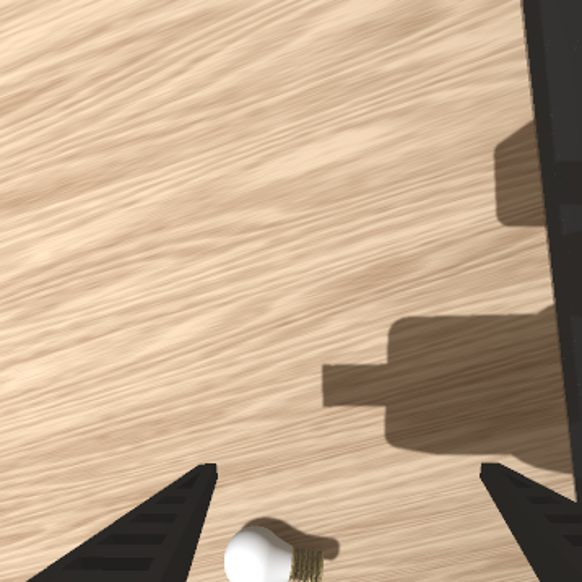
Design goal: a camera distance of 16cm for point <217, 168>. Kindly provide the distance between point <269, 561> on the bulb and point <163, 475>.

Approx. 7cm

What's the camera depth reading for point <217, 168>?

Approx. 18cm

